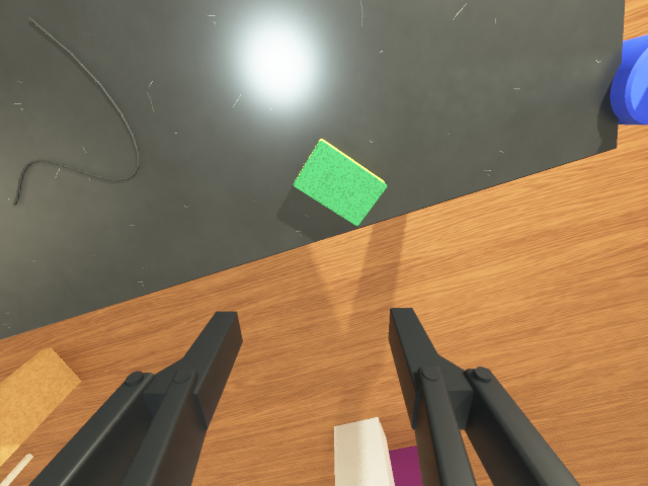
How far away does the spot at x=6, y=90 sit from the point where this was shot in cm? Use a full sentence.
Seen from the camera, the spot at x=6, y=90 lies at a depth of 31.8 cm.
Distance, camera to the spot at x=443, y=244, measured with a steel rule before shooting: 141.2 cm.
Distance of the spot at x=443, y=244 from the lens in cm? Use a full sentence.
The spot at x=443, y=244 sits 141.2 cm from the camera.
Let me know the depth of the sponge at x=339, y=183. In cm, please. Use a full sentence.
The z-distance from the camera to the sponge at x=339, y=183 is 32.7 cm.
